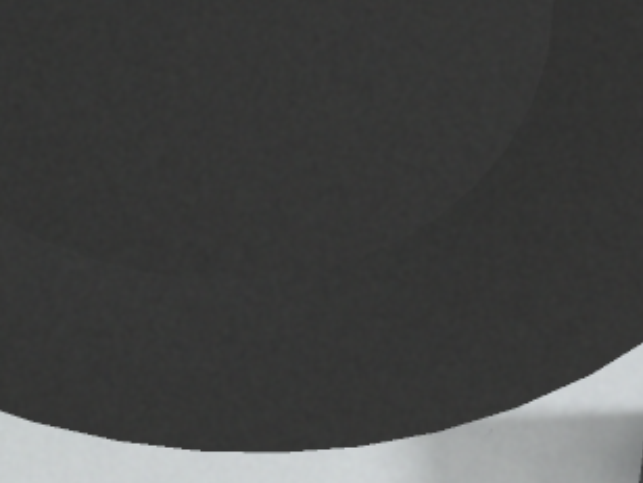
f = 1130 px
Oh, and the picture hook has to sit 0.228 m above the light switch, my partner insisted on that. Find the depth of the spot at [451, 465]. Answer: 0.327 m
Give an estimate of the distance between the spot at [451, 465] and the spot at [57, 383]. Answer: 0.116 m
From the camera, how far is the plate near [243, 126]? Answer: 0.236 m
